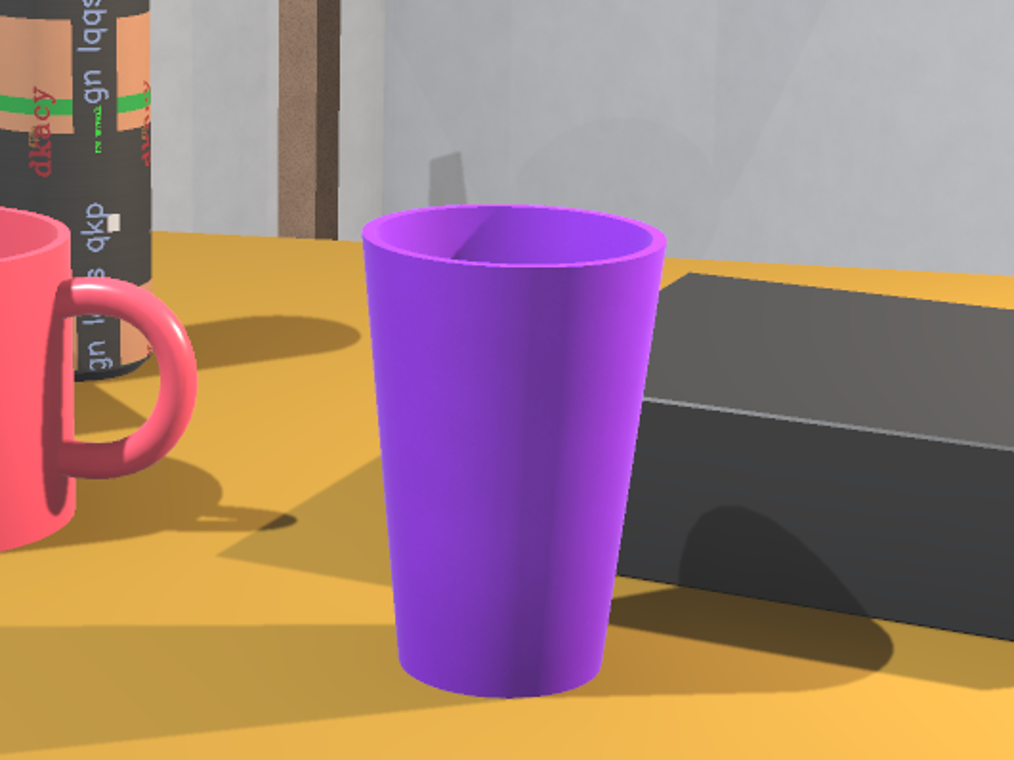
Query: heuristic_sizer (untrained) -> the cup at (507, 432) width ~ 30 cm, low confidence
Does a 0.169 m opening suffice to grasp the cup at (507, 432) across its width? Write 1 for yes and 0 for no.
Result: 1
